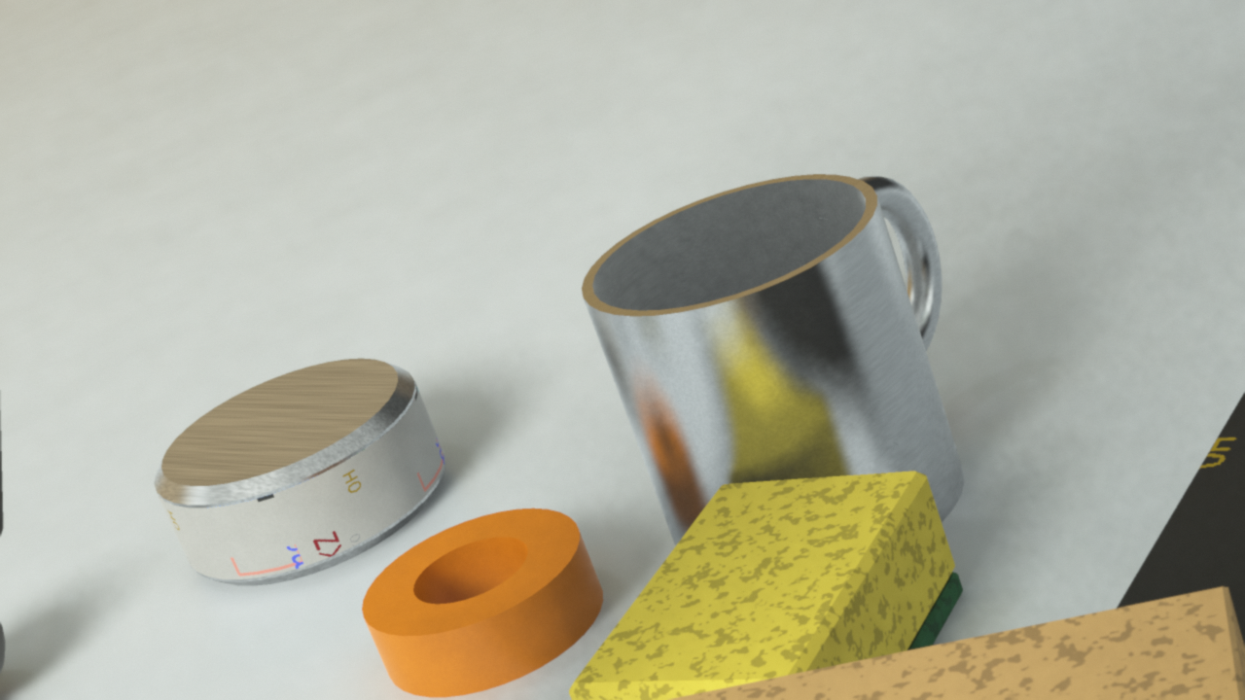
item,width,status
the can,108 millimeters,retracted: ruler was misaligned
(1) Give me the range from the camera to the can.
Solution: Estimated at 682 millimeters.
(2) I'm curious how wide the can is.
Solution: 83 millimeters wide.
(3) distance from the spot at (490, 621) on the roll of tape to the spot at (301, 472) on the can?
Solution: About 114 millimeters.
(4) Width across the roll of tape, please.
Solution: I'd estimate 59 millimeters.
